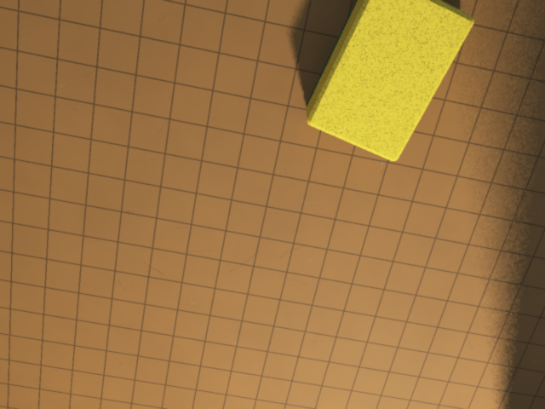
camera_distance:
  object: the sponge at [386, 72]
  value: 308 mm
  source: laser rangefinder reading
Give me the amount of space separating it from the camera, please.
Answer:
308 mm
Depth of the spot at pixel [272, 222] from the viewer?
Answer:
Approx. 377 mm
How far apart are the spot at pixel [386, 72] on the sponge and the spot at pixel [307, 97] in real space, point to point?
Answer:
Approx. 51 mm
